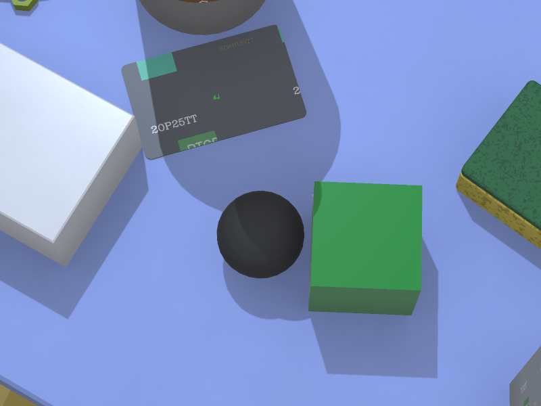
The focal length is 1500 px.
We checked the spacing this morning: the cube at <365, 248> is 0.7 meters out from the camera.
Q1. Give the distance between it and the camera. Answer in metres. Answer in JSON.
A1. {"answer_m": 0.7}

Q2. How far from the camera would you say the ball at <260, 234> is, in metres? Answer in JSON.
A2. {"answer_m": 0.711}

